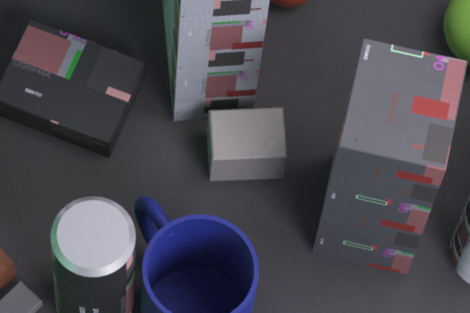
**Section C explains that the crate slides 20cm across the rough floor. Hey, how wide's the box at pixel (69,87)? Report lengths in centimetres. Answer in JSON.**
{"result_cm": 9}

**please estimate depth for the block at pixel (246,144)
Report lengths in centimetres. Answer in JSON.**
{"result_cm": 151}

